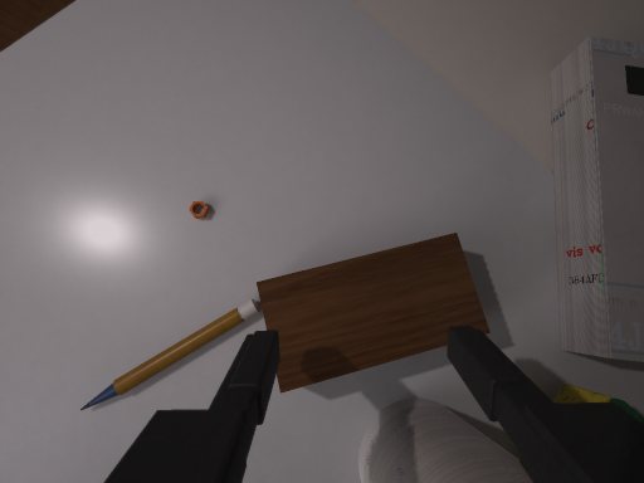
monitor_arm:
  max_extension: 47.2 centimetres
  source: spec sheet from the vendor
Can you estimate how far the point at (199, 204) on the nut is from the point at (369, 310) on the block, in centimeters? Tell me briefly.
Approximately 12.1 centimetres.
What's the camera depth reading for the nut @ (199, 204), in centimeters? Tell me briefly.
Estimated at 20.1 centimetres.
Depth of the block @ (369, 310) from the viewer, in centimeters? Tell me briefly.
Somewhere near 16.6 centimetres.
